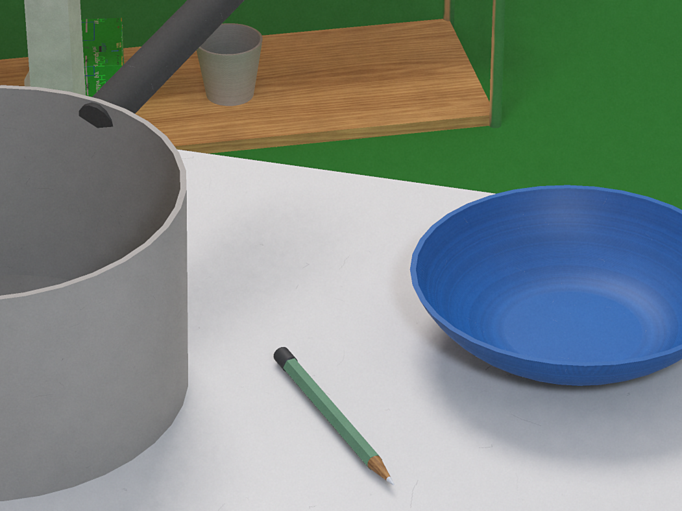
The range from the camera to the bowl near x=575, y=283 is 143 centimetres.
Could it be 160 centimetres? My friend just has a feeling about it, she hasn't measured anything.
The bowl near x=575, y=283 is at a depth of 143 centimetres.
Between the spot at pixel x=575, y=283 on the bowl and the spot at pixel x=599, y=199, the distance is 5 centimetres.
